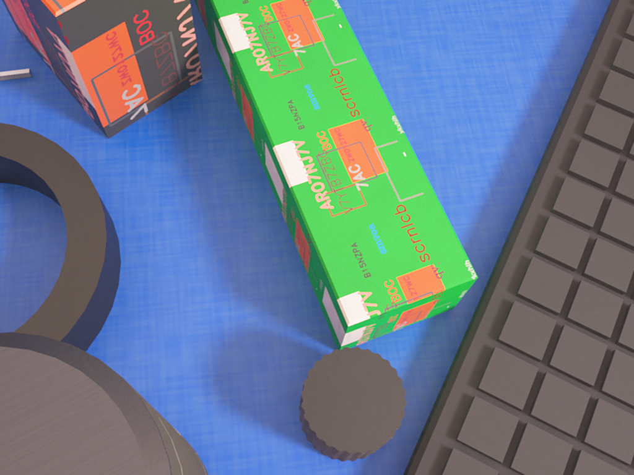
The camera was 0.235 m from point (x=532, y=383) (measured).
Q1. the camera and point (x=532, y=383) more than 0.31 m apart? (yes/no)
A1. No

